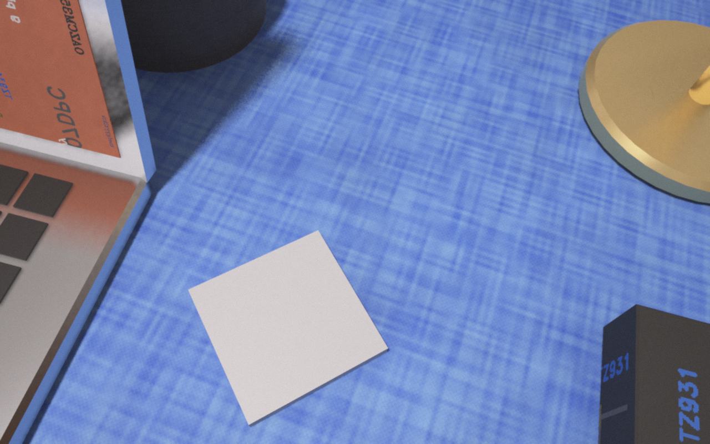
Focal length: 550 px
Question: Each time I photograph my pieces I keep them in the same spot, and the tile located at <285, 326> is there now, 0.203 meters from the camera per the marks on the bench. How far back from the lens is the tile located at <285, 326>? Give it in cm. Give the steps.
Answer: Depth = 20.3 cm (as stated)
No estimate is needed, so the answer is 20.3 cm.
